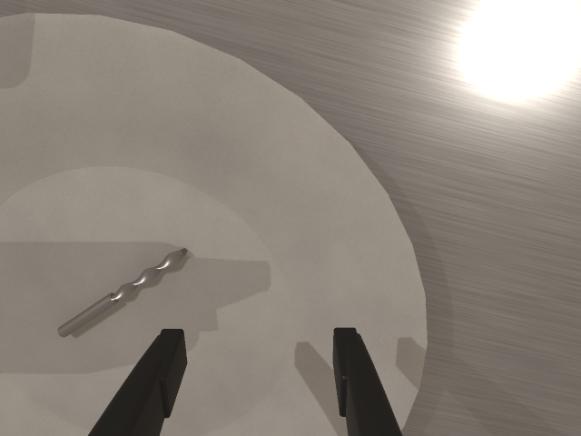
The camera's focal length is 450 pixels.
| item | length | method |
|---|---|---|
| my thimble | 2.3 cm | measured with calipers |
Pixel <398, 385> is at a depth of 17.9 cm.
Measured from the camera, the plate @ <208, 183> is 16.7 cm away.
